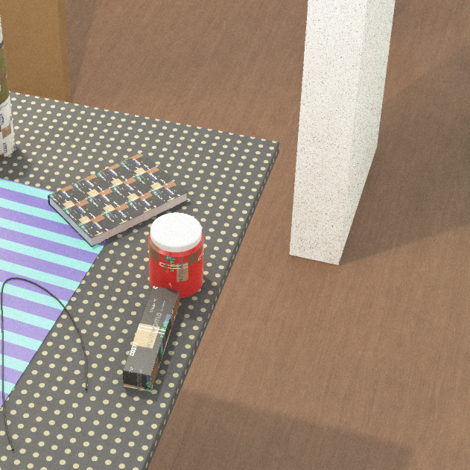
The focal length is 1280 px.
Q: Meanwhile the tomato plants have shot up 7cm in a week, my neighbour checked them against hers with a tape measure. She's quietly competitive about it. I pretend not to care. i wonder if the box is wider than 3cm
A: Yes
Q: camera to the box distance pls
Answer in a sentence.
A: The box is at a depth of 196cm.
